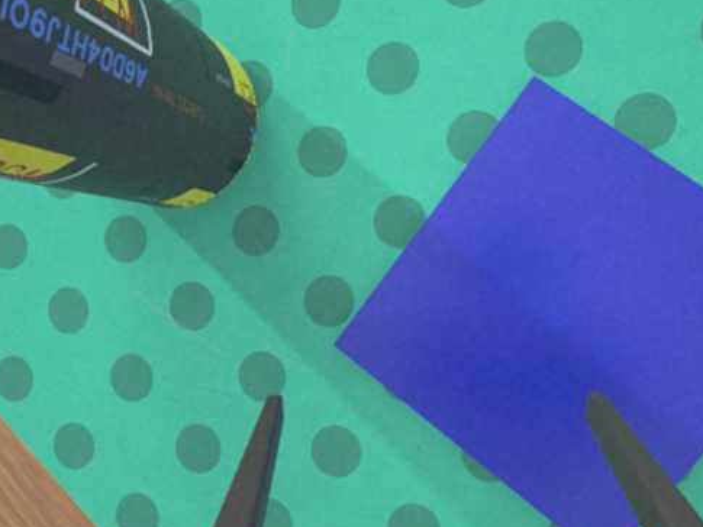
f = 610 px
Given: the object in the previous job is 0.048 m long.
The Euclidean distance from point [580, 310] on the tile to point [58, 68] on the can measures 0.133 m.
